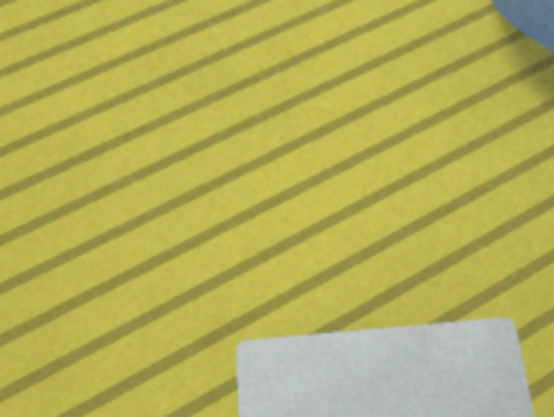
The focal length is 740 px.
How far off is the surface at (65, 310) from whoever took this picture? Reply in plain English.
The depth of the surface at (65, 310) is 9.3 in.
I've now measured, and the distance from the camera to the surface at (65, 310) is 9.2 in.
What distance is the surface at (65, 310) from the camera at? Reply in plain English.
The distance between the lens and the surface at (65, 310) is 9.2 in.
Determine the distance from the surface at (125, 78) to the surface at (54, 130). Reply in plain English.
A string stretched from the surface at (125, 78) to the surface at (54, 130) would measure 1.2 in.
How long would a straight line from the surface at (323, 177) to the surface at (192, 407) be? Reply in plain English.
Between the surface at (323, 177) and the surface at (192, 407), the distance is 3.5 in.
